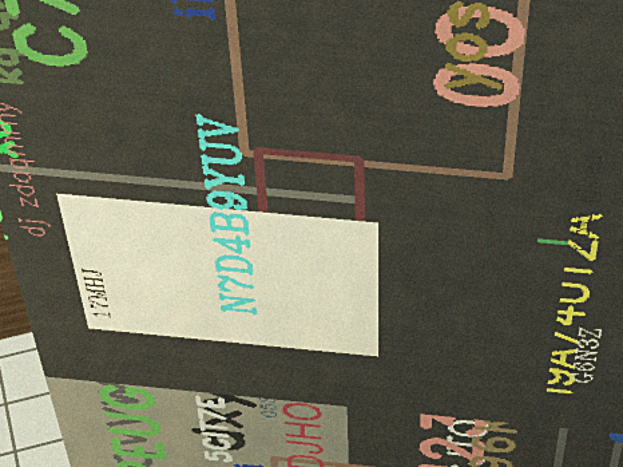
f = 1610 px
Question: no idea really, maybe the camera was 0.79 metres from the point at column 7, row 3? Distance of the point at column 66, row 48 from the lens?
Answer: 0.24 metres.

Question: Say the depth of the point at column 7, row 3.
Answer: 0.234 metres.

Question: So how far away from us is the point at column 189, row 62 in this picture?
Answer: 0.238 metres.

